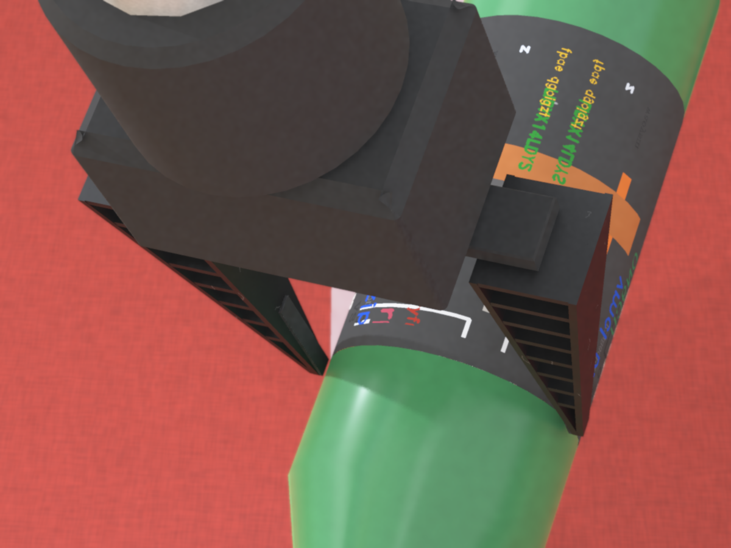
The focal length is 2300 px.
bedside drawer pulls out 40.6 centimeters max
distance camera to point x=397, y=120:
48.9 centimeters
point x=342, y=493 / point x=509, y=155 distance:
10.9 centimeters
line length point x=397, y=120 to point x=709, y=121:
164.1 centimeters
